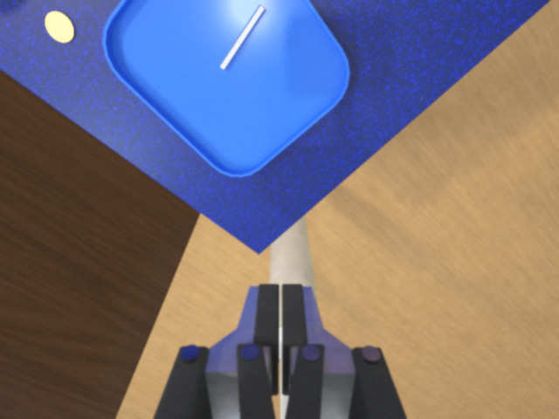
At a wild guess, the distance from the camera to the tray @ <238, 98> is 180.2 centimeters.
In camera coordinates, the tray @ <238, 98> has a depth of 32.4 centimeters.
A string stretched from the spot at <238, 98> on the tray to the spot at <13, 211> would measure 54.7 centimeters.
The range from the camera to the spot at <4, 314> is 47.8 centimeters.
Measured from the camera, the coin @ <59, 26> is 29.2 centimeters away.
